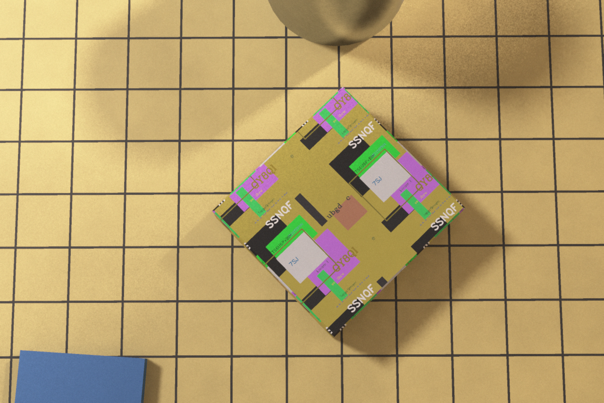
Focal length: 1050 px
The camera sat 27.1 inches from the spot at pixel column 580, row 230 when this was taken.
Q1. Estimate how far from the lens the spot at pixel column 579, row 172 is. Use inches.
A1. 27.3

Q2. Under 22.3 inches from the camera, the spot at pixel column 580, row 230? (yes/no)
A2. No.

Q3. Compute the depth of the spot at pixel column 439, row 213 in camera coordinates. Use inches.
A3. 25.7

